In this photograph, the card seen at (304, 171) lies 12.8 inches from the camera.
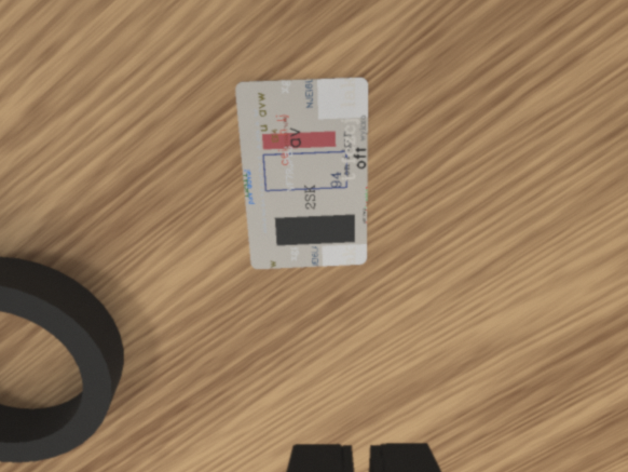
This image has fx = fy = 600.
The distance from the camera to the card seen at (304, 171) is 12.8 inches.
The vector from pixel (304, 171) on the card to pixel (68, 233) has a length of 5.4 inches.
